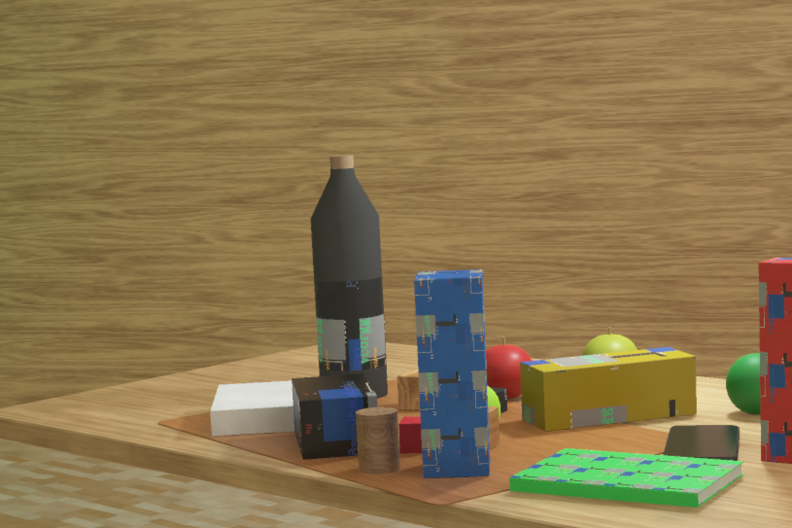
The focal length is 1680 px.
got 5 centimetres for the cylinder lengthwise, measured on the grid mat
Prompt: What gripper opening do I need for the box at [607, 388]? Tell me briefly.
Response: 6 centimetres

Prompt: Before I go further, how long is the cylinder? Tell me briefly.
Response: The answer is 5 centimetres.

